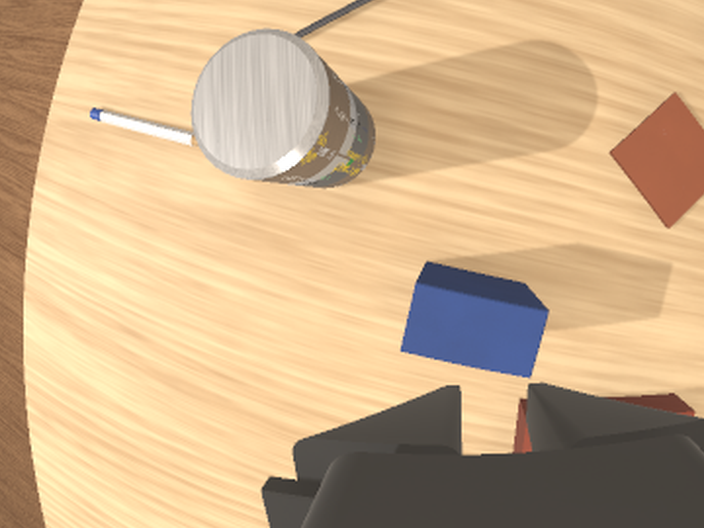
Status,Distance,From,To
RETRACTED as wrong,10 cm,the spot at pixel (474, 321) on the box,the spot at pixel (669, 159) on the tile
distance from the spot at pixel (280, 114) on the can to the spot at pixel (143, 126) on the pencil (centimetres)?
Approximately 19.8 centimeters.
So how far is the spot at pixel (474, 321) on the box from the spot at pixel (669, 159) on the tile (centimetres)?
Approximately 17.8 centimeters.
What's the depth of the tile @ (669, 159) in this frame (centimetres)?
Approximately 24.8 centimeters.
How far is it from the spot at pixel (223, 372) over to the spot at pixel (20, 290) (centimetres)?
Approximately 180.3 centimeters.
